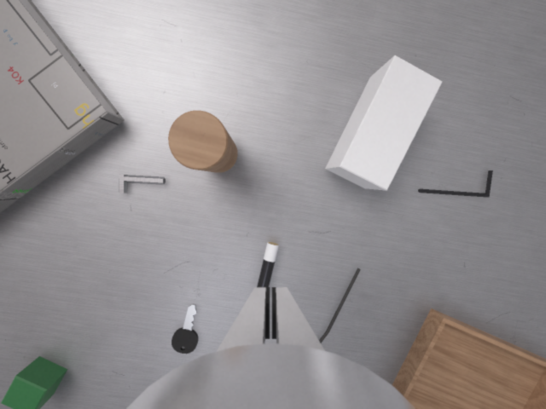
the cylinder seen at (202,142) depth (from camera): 158 millimeters
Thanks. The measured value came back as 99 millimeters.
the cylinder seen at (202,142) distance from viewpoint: 99 millimeters
